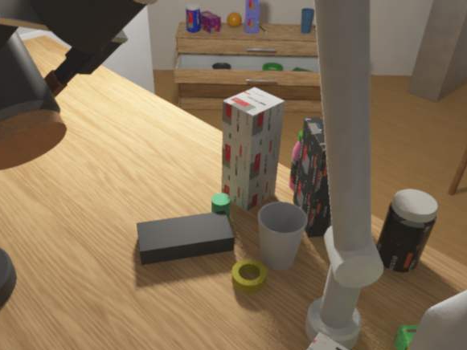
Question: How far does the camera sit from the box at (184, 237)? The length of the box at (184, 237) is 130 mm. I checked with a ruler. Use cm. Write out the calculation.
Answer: Real span = 13.0 cm (as stated)
Edge pixels: (139, 243), (231, 230)
Span in pixels = √((231 - 139)² + (243 - 230)²) = 93 px
Focal length ≈ 450 px
Distance from the camera = focal length · real span / span in pixels = 450 · 13.0 / 93 = 62.9 cm
